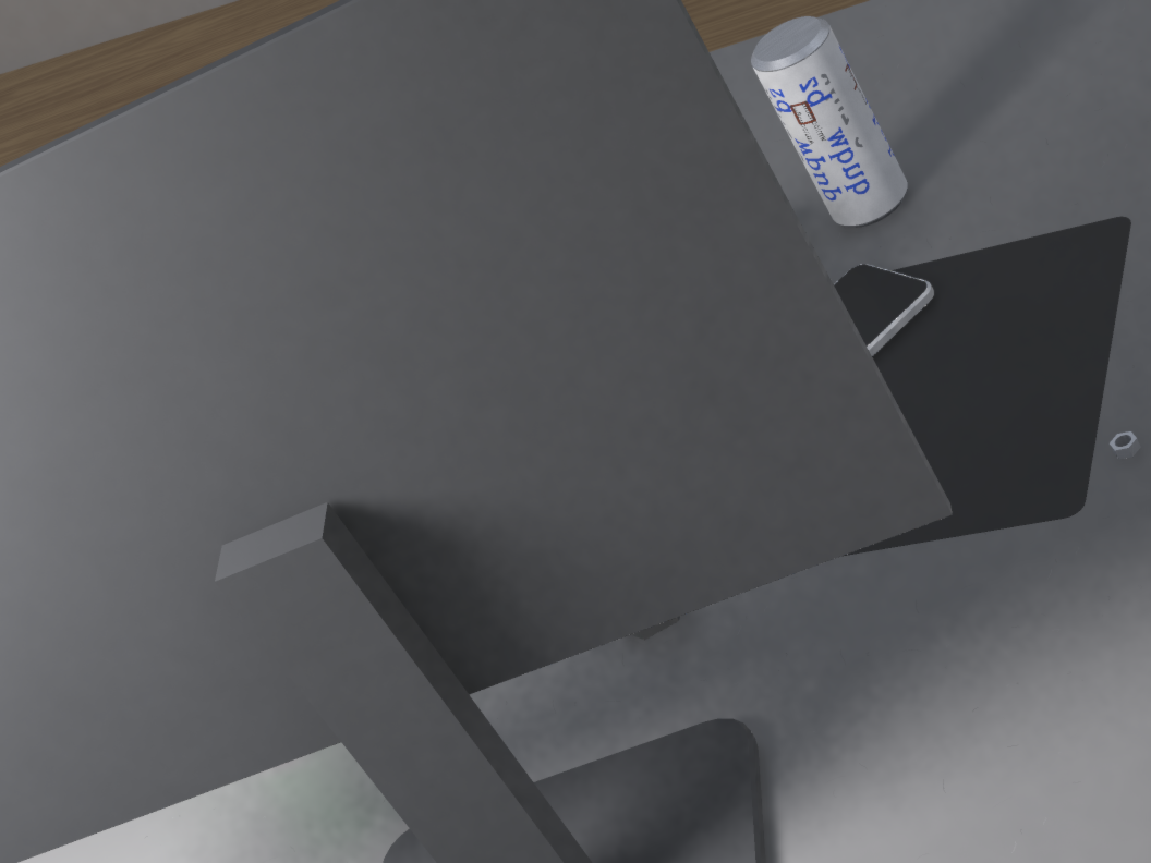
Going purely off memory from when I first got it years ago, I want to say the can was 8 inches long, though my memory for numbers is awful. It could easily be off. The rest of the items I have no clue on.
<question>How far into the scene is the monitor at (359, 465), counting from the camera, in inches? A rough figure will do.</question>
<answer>40 inches</answer>
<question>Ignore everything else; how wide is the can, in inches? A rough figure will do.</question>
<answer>2 inches</answer>
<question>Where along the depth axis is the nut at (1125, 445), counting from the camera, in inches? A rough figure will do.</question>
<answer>49 inches</answer>
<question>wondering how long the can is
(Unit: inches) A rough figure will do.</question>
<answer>6 inches</answer>
